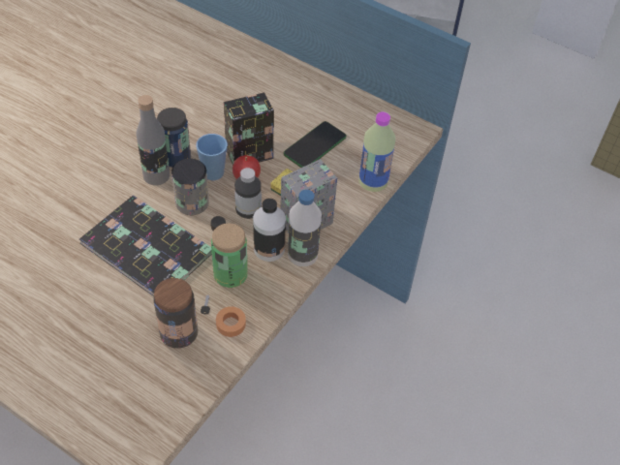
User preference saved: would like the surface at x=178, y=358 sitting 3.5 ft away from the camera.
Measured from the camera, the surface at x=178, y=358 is 5.3 ft away.
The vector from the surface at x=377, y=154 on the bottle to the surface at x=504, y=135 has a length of 4.7 ft.
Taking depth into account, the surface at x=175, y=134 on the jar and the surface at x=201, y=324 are 1.4 ft apart.
